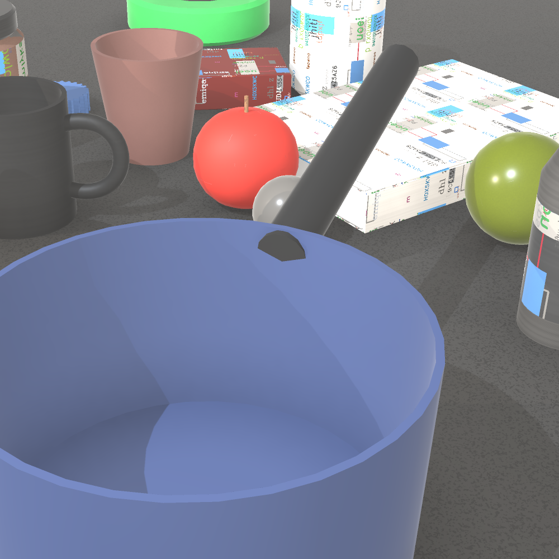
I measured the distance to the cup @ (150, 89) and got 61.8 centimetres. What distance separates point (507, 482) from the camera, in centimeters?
about 39.6 centimetres
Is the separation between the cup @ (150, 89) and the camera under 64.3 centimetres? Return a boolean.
true
